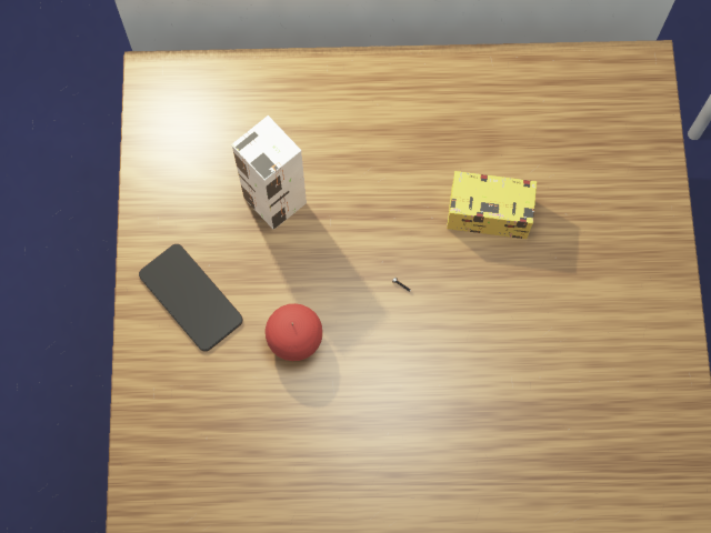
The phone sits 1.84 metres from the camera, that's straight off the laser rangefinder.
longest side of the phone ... 0.16 metres
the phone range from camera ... 1.84 metres
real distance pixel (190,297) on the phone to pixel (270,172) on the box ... 0.26 metres
